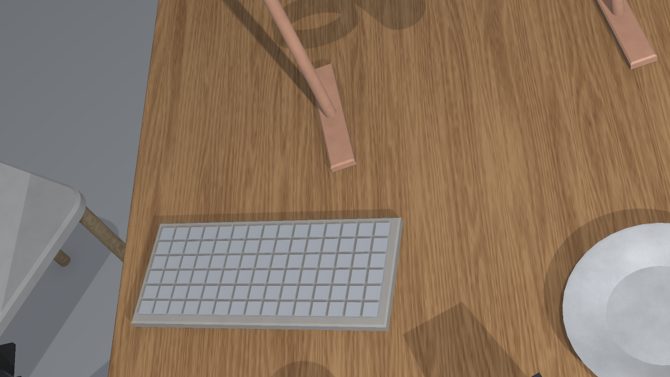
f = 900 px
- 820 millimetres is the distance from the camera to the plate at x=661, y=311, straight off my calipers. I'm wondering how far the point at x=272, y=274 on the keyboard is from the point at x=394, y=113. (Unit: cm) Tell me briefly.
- 24.2cm
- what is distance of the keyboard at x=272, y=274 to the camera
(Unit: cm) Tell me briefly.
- 96.2cm.
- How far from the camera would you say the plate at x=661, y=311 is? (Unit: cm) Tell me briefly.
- Depth: 82cm.
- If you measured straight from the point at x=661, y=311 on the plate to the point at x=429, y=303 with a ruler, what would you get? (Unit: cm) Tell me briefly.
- Straight line: 22.2cm.
